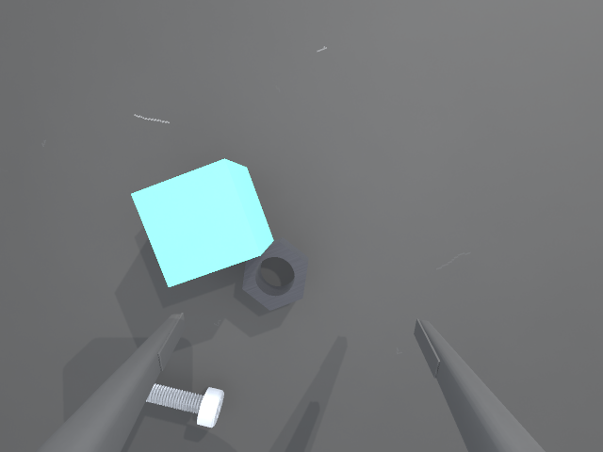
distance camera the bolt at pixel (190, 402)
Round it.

14 cm.

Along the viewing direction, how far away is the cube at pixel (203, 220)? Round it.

11 cm.

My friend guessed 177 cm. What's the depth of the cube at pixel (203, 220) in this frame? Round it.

11 cm.

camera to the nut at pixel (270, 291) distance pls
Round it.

14 cm.

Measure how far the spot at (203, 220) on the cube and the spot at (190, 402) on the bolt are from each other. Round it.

9 cm.

